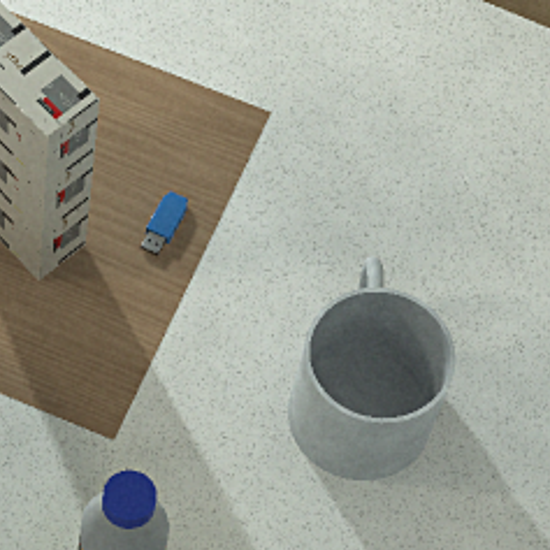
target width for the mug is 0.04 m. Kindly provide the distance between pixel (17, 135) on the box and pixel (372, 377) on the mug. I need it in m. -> 0.28
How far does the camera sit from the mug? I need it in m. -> 1.67
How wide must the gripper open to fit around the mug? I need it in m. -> 0.09
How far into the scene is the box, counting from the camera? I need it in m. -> 1.57
